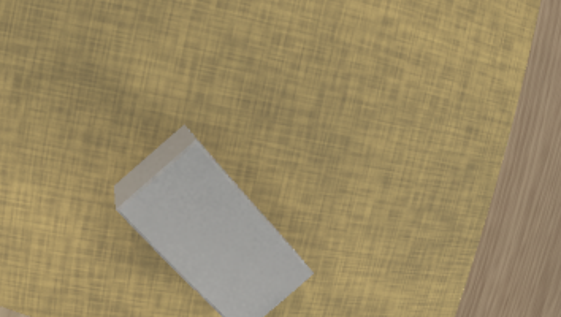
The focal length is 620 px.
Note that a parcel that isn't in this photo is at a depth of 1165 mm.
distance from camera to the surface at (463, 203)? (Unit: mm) 353 mm
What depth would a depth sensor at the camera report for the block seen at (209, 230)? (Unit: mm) 270 mm
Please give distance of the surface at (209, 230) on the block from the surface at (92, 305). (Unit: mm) 87 mm
